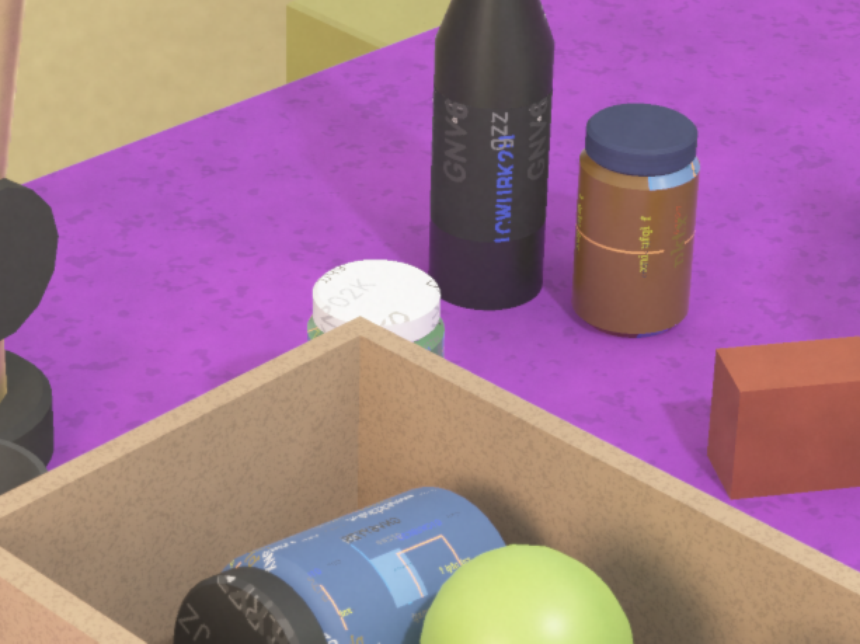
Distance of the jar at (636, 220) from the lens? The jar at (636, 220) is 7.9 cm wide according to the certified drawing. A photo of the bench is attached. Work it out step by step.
Real span ≈ 7.9 cm (from the question)
Endpoints: (577, 215), (695, 225)
Span in the image = √((695 − 577)² + (225 − 215)²) = 118 px
Focal length ≈ 2630 px
Depth = focal length × real span ÷ span in the image = 2630 × 7.9 ÷ 118 = 176.1 cm
